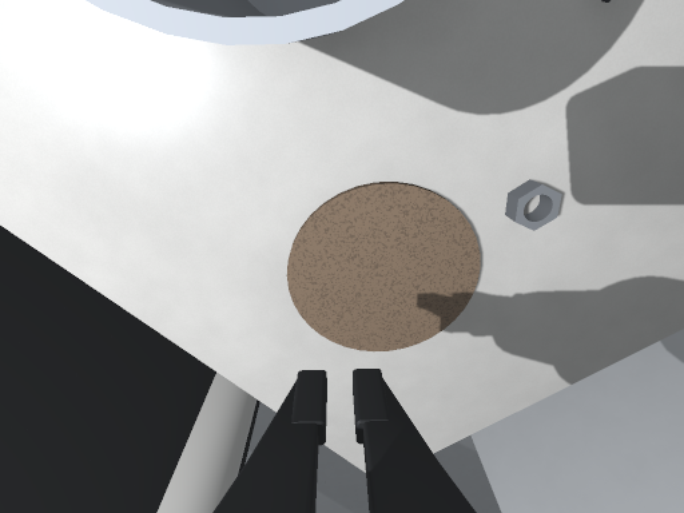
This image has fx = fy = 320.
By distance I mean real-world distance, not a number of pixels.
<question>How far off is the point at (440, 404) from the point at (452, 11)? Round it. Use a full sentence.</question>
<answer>The Euclidean distance from the point at (452, 11) to the point at (440, 404) measures 0.22 meters.</answer>
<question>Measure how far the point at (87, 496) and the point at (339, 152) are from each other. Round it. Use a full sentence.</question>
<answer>A string stretched from the point at (87, 496) to the point at (339, 152) would measure 0.37 meters.</answer>
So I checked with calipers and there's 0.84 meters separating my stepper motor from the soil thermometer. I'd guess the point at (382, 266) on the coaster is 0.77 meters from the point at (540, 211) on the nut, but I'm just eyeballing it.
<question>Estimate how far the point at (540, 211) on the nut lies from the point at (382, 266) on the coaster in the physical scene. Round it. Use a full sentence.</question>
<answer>Measured point to point, the point at (382, 266) on the coaster and the point at (540, 211) on the nut are 0.08 meters apart.</answer>
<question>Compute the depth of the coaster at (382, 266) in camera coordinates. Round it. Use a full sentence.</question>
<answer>The coaster at (382, 266) is at a depth of 0.16 meters.</answer>
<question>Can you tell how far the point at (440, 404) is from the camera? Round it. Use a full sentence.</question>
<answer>The depth of the point at (440, 404) is 0.22 meters.</answer>
